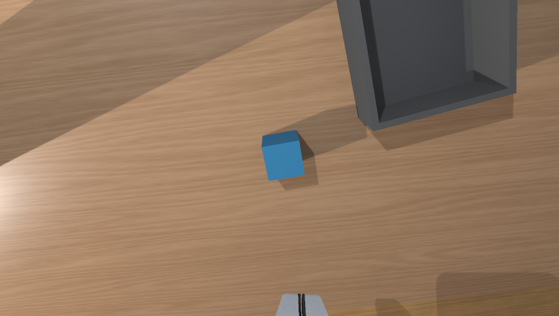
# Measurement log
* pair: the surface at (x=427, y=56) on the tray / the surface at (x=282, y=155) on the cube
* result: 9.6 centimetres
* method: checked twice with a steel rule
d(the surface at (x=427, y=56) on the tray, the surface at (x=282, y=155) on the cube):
9.6 centimetres
